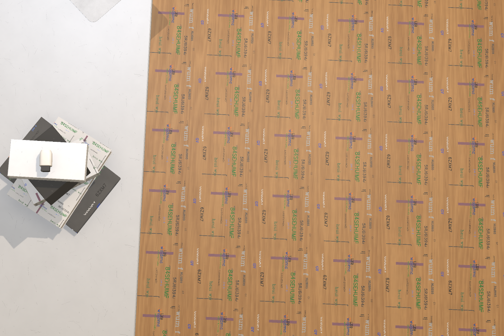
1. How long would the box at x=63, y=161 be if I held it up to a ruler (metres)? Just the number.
0.15
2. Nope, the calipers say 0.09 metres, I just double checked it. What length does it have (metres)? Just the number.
0.09
